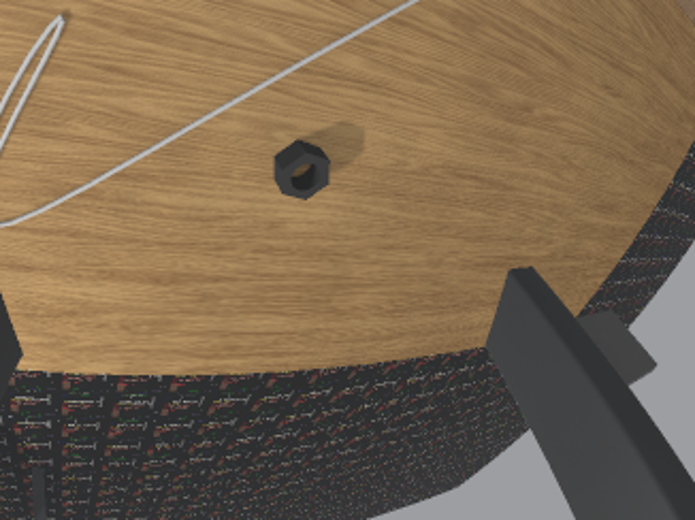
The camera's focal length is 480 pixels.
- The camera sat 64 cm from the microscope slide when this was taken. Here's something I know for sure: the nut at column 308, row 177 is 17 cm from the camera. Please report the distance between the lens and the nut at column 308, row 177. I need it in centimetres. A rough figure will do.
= 17
